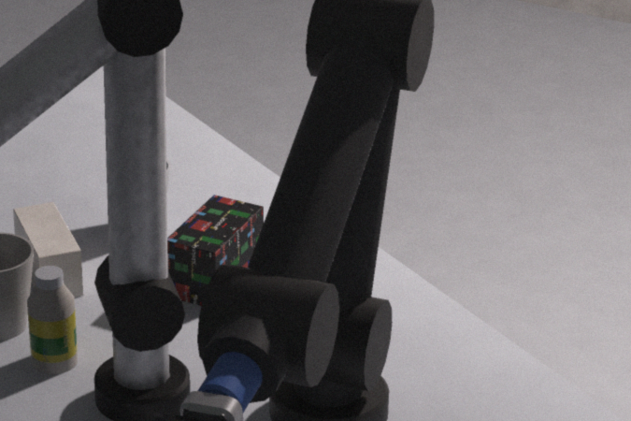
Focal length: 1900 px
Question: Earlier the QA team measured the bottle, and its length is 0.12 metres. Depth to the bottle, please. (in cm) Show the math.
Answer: True size ≈ 12.0 cm (from the question)
Edges: (48, 265), (55, 373)
Apparent size = sqrt((55 - 48)^2 + (373 - 265)^2) = 108 px
Distance from the camera = focal length * true size / apparent size = 1900 * 12.0 / 108 = 211.1 cm
